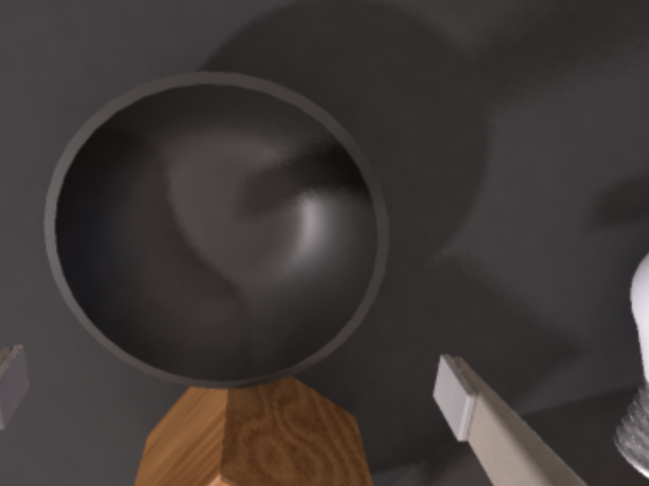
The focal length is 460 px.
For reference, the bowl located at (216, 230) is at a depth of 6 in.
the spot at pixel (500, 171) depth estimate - 6 in
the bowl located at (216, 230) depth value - 6 in
